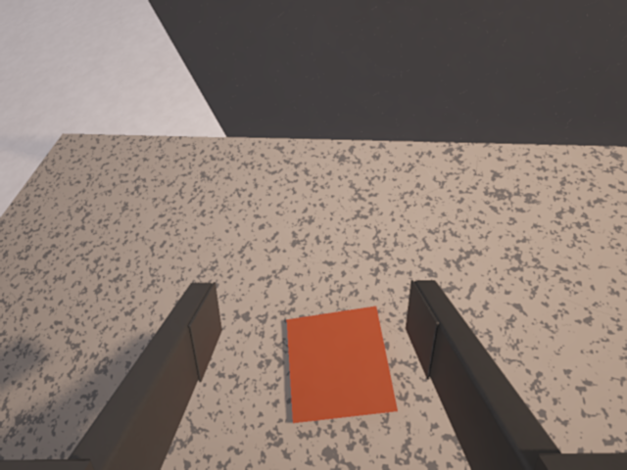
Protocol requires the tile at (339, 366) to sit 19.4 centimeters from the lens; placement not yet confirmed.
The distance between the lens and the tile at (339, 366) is 22 centimeters.
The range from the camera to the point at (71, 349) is 26.8 centimeters.
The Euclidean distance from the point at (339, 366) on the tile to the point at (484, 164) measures 21.3 centimeters.
